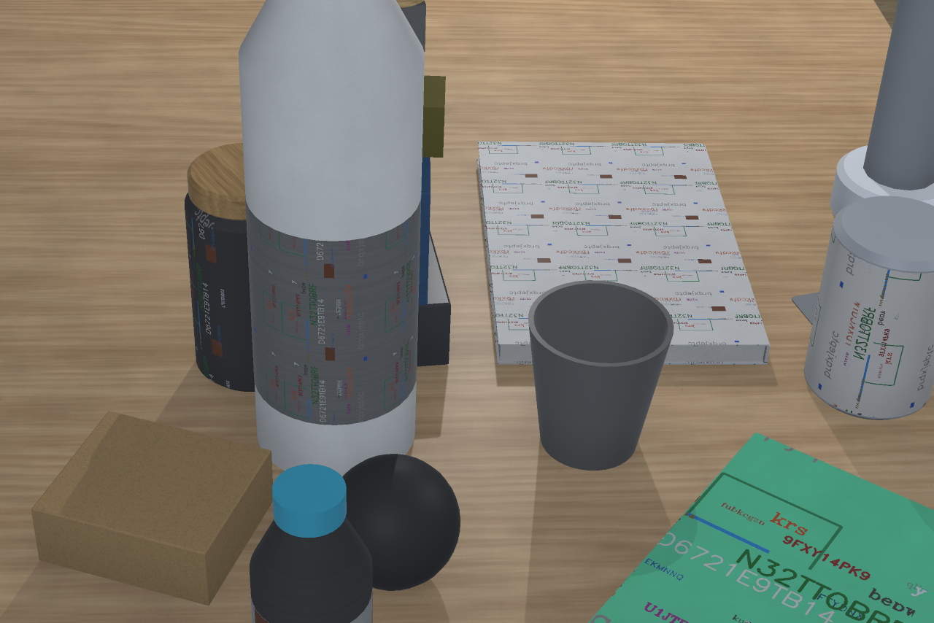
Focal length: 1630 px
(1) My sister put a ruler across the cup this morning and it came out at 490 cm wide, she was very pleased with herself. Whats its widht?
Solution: That 490 cm doesn't fit this picture. I'd estimate 6.7 cm.
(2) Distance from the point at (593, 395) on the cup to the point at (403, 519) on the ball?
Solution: Roughly 13.5 cm
